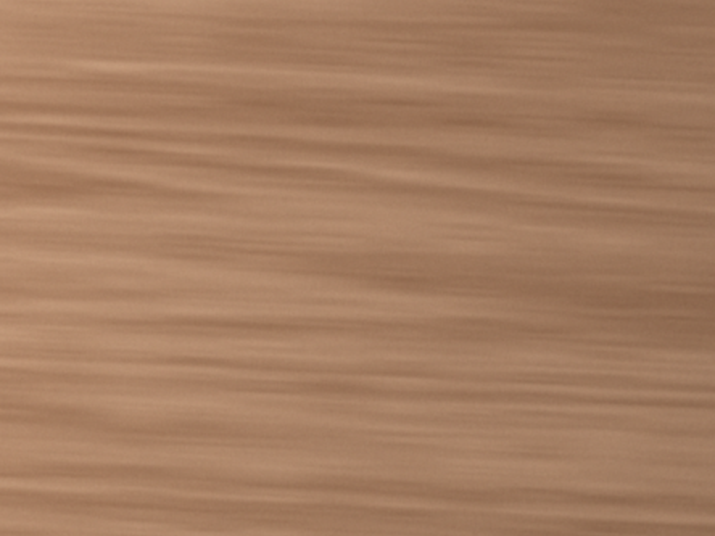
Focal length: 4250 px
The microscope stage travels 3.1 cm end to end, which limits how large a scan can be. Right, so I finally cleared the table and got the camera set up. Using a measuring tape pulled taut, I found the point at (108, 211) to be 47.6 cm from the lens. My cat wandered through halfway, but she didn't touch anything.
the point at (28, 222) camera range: 47.8 cm
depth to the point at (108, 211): 47.6 cm
